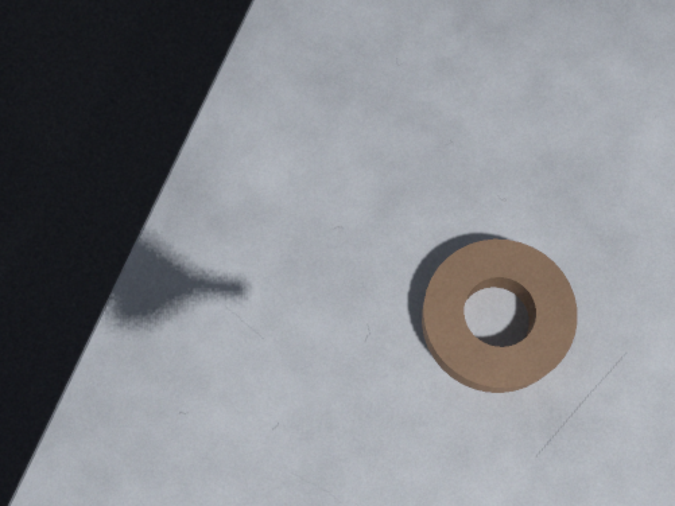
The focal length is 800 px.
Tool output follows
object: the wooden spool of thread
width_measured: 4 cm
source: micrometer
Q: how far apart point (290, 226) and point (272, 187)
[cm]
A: Estimated: 2.3 centimetres.
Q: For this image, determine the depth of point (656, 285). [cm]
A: Its depth is about 37.7 centimetres.
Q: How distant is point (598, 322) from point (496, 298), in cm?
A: Straight line: 4.8 centimetres.
